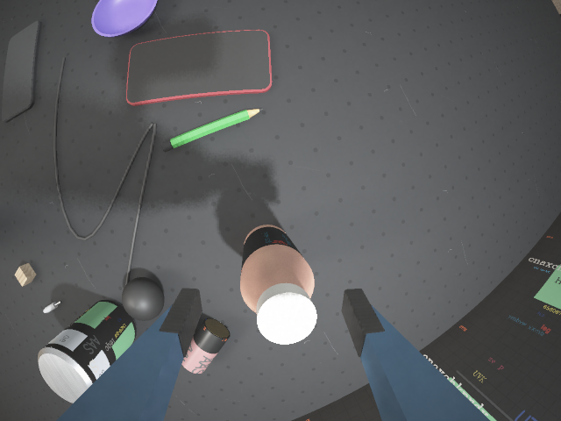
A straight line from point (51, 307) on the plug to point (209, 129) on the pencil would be 30.9 centimeters long.
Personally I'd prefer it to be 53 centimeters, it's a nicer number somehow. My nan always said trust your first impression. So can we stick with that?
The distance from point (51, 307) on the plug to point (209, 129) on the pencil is 30.9 centimeters.
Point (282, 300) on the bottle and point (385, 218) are 20.8 centimeters apart.
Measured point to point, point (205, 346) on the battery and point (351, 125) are 28.2 centimeters apart.
